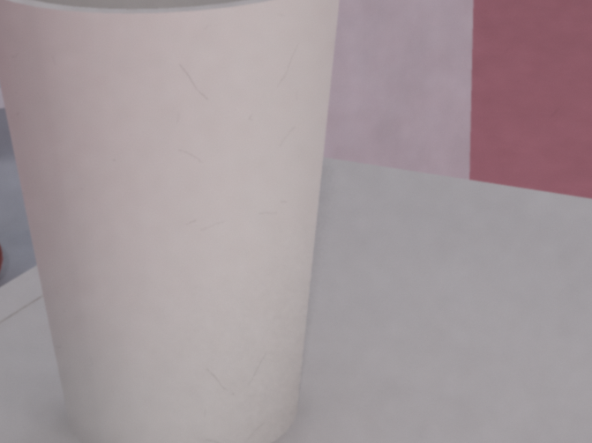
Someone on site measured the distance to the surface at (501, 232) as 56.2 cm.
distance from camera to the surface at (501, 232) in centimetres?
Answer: 56.2cm
